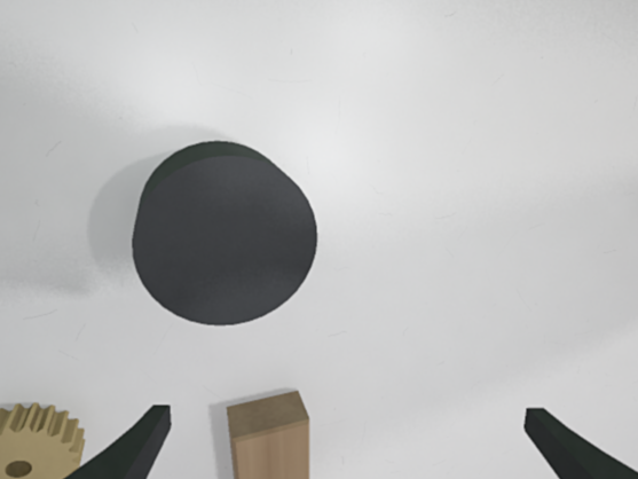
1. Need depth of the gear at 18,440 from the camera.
approximately 13.5 centimetres
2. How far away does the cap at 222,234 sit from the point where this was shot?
approximately 11.6 centimetres
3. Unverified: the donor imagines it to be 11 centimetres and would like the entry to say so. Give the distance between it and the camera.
approximately 11.6 centimetres
